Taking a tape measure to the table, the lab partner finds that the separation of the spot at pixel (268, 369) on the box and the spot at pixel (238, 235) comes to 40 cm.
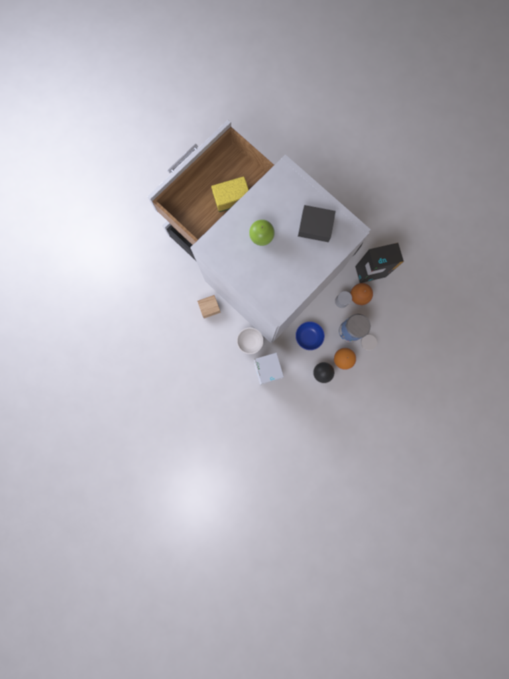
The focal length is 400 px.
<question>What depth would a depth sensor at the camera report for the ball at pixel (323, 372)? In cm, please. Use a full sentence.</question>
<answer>The camera is separated from the ball at pixel (323, 372) by 134.3 cm.</answer>
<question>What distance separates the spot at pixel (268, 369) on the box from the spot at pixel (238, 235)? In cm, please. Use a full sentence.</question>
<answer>The straight-line distance between the spot at pixel (268, 369) on the box and the spot at pixel (238, 235) is 40 cm.</answer>
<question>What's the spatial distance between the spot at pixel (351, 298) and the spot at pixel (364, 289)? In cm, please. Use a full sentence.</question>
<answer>Measured point to point, the spot at pixel (351, 298) and the spot at pixel (364, 289) are 5.2 cm apart.</answer>
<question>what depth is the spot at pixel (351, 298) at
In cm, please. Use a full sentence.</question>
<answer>The z-distance from the camera to the spot at pixel (351, 298) is 139.9 cm.</answer>
